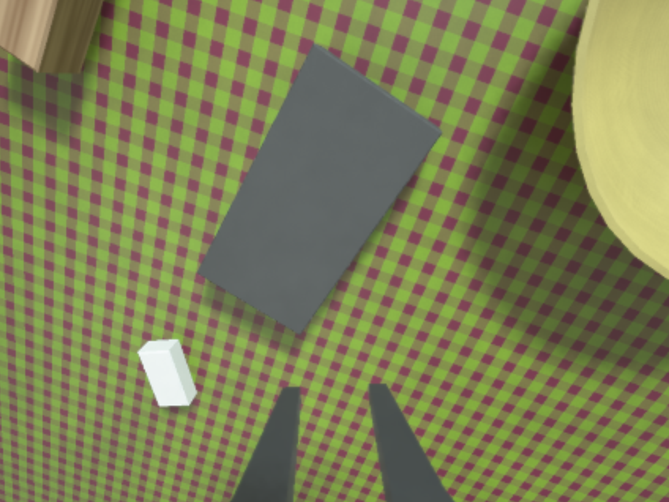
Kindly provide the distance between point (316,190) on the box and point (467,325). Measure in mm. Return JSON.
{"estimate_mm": 126}
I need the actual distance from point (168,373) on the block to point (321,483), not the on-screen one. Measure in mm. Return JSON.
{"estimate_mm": 149}
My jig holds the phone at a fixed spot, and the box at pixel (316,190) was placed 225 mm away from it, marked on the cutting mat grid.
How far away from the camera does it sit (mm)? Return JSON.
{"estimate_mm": 225}
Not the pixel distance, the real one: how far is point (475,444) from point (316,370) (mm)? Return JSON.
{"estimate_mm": 123}
